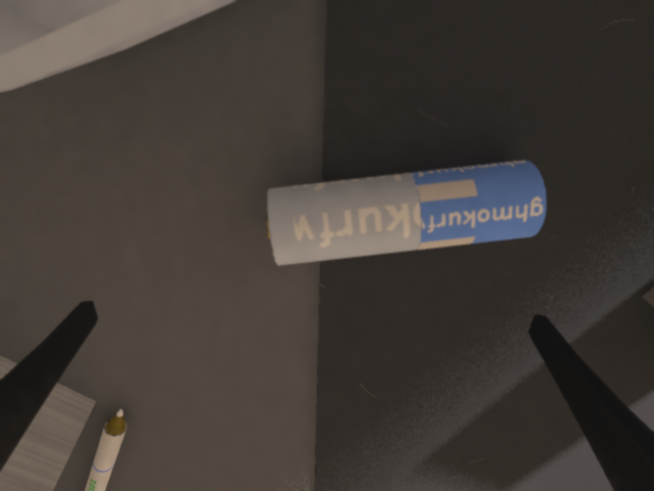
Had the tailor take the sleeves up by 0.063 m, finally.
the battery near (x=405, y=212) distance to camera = 0.104 m
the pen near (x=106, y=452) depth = 0.167 m
